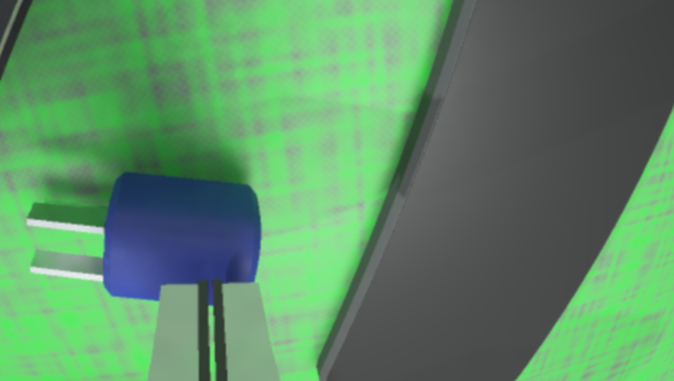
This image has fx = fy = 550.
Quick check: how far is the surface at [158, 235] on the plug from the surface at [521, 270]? 10.1 centimetres
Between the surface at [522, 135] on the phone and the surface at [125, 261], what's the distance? 9.3 centimetres
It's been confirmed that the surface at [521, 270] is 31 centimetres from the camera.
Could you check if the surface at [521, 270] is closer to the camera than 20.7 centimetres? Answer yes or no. no
